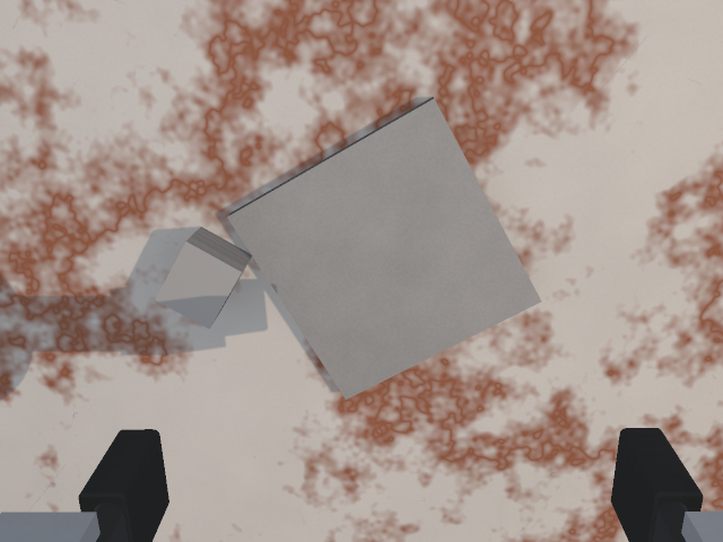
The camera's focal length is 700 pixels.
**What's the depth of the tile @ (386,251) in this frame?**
Close to 9.1 inches.

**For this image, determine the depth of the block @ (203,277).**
Looks like 8.9 inches.

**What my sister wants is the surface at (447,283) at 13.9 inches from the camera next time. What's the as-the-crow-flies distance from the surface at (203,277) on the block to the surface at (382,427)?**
approx 3.5 inches

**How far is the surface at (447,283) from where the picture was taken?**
I'd say 9.2 inches.

